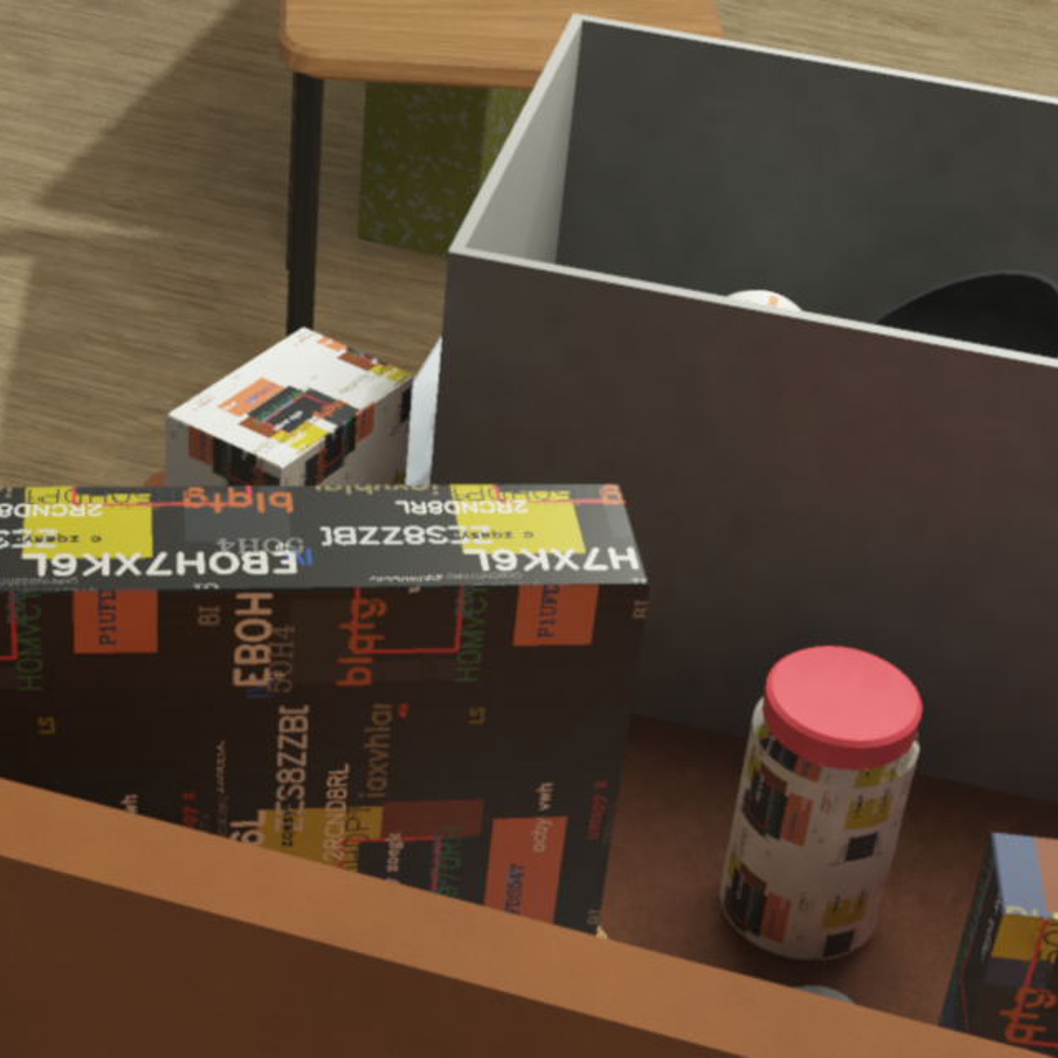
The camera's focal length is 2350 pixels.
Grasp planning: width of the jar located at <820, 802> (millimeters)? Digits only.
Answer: 63
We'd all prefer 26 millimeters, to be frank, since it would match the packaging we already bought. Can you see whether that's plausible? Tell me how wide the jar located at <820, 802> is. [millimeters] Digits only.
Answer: 63
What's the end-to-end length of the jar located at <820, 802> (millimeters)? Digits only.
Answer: 129
